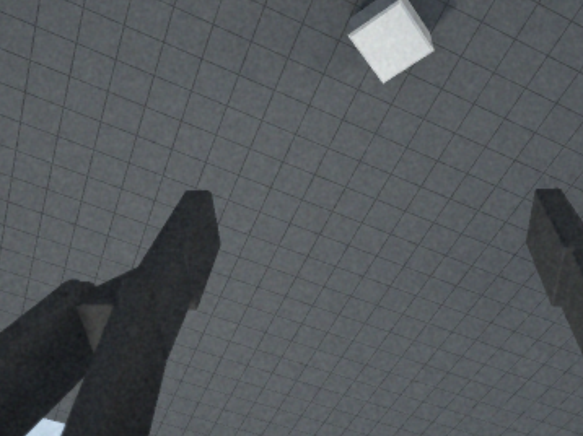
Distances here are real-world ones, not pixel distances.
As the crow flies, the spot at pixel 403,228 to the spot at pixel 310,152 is 8.1 cm.
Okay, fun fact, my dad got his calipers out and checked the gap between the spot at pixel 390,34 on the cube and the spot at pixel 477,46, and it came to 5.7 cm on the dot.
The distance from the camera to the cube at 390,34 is 24.3 cm.
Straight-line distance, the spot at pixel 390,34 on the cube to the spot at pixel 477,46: 5.7 cm.
